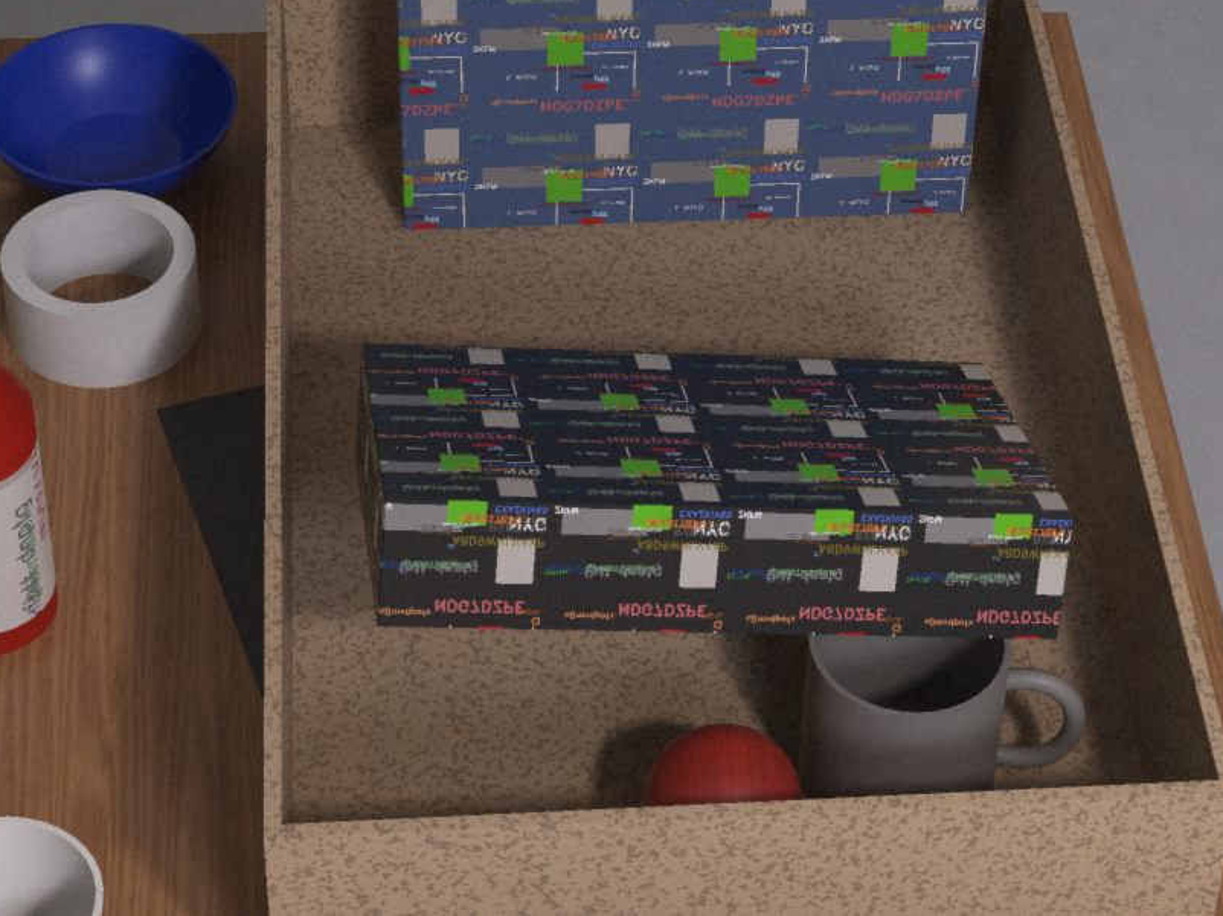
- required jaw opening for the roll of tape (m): 0.1
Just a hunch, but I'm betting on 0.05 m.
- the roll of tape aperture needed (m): 0.1
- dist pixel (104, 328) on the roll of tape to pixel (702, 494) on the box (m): 0.4
